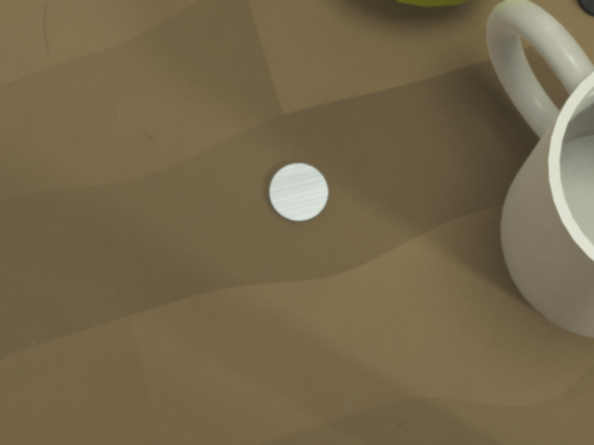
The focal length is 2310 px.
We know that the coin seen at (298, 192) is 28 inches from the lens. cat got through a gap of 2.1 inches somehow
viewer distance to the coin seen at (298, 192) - 28 inches
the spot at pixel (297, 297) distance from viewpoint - 27.9 inches
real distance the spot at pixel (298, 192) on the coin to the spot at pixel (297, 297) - 1.3 inches
